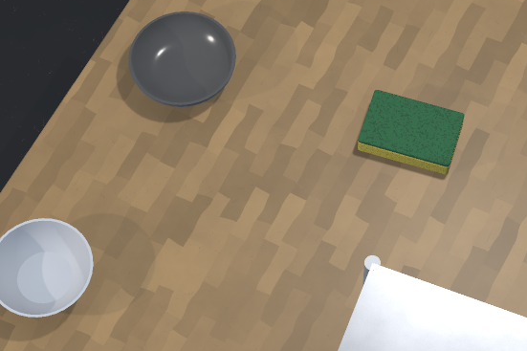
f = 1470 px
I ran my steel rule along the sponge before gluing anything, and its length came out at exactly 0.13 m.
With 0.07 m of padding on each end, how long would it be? 0.27 m.
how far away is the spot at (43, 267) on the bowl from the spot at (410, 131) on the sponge 0.52 m.
